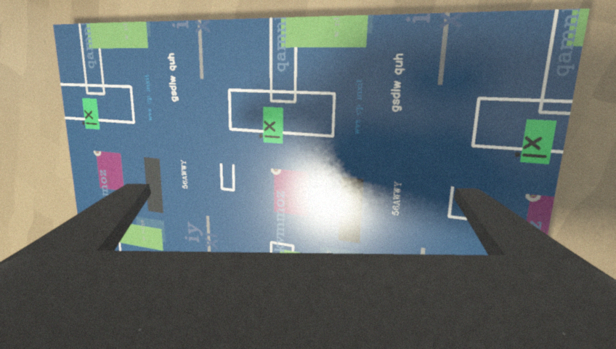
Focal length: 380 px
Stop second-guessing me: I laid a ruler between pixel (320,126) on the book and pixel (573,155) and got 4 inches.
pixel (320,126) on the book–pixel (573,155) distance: 4 inches
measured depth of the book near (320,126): 7 inches
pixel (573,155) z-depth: 6 inches
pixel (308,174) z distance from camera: 7 inches
